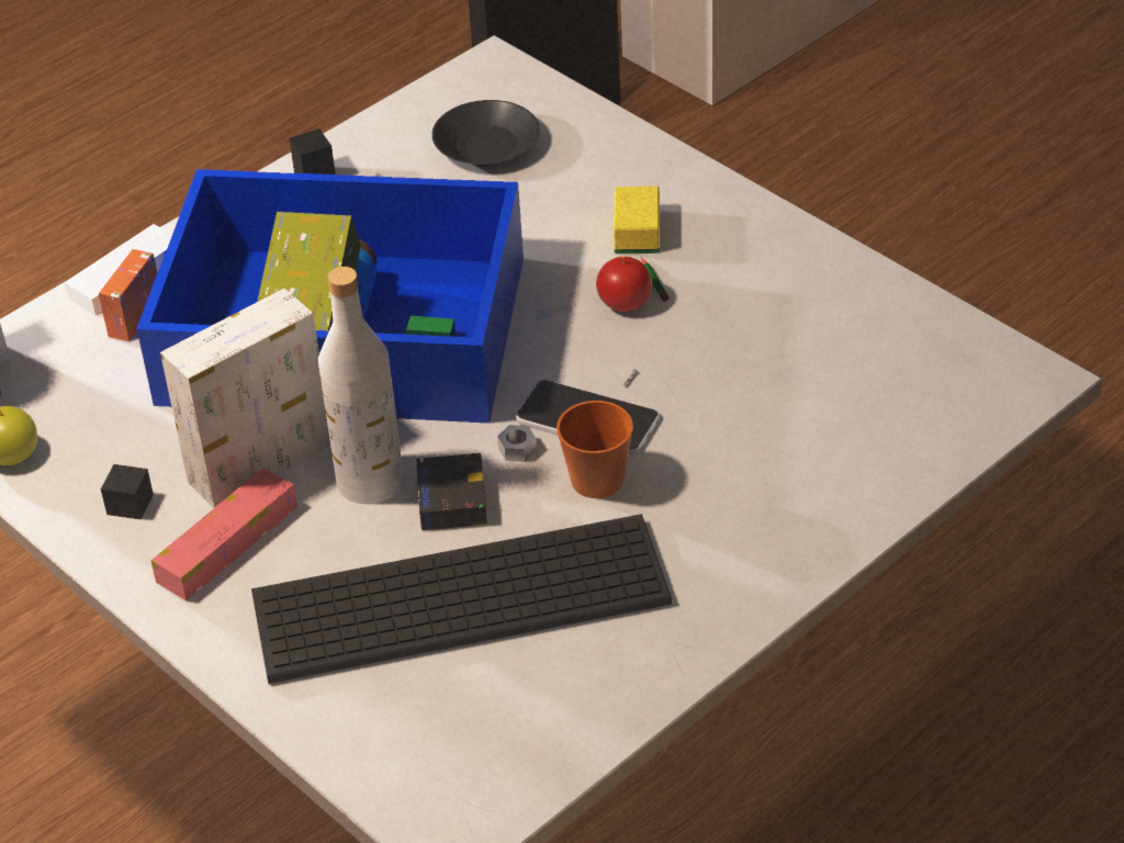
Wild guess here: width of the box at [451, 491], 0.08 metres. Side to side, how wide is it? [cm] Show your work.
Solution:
Distance from the camera ≈ 267.9 cm
Opposite edges: (418, 494), (483, 488)
Apparent span = sqrt((483 - 418)^2 + (494 - 488)^2) = 65 px
Focal length ≈ 2420 px
Physical span = distance from the camera * apparent span / focal length = 267.9 * 65 / 2420 = 7.2 cm
